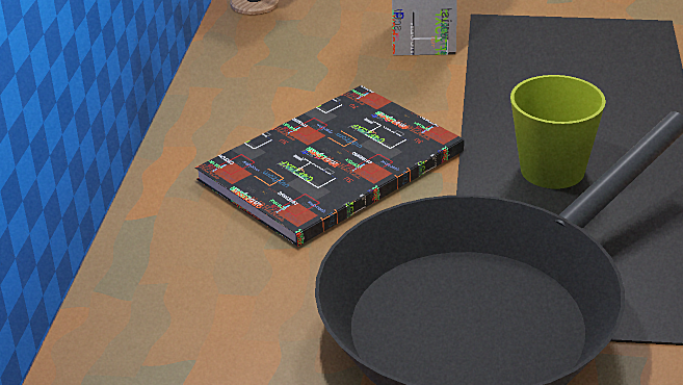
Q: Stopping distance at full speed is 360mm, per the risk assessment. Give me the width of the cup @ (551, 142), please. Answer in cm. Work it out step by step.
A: Depth ≈ 111.3 cm
Edge pixels: (516, 131), (596, 131)
Size in pixels = 596 - 516 = 80 px
Focal length ≈ 1230 px
Actual size = depth * size in pixels / focal length = 111.3 * 80 / 1230 = 7.2 cm
